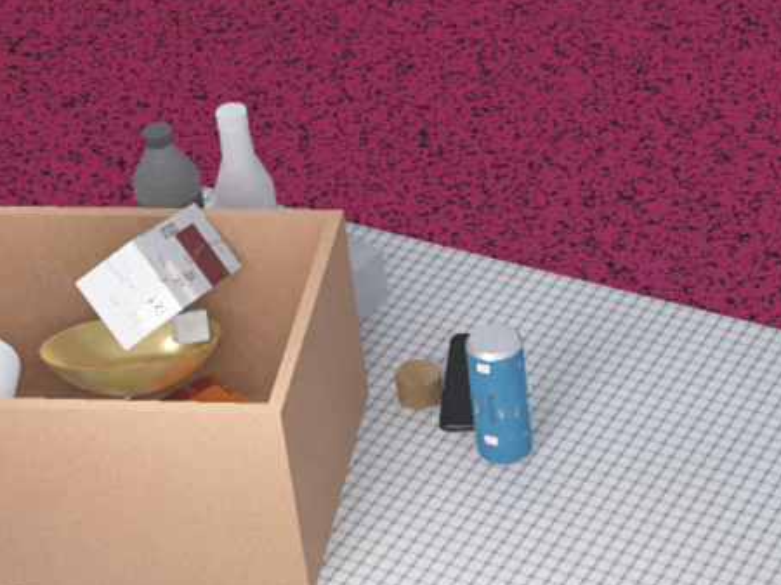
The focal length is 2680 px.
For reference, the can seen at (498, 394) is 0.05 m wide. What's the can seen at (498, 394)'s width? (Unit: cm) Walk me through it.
Real size ≈ 5.0 cm (from the question)
So the width is 5.0 cm.
